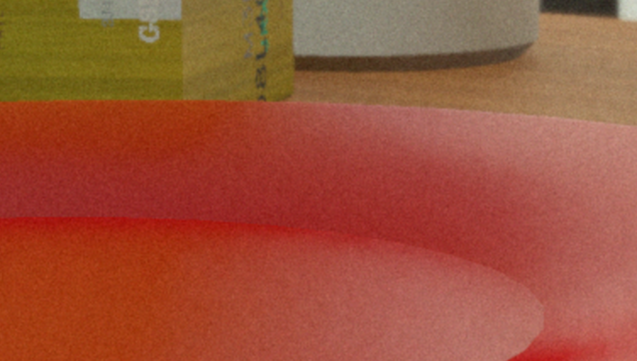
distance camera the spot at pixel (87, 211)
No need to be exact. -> 36 cm
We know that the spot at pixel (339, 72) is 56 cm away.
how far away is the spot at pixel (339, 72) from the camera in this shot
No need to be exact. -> 56 cm
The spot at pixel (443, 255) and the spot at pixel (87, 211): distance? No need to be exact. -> 6 cm
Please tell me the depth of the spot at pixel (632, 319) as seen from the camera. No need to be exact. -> 27 cm
